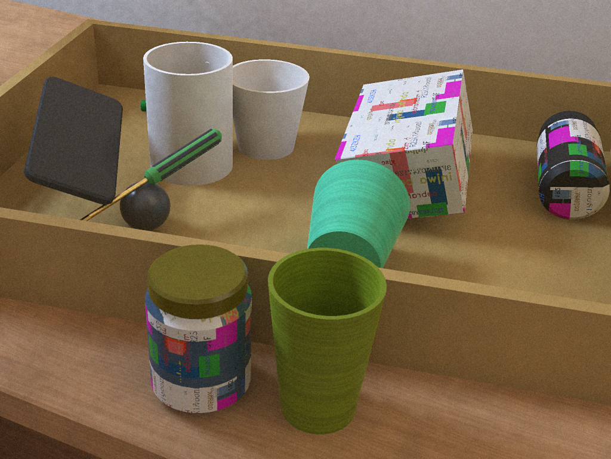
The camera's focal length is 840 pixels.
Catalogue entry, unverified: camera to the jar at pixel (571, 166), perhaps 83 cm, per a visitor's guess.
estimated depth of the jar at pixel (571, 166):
74 cm
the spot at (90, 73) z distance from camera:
95 cm
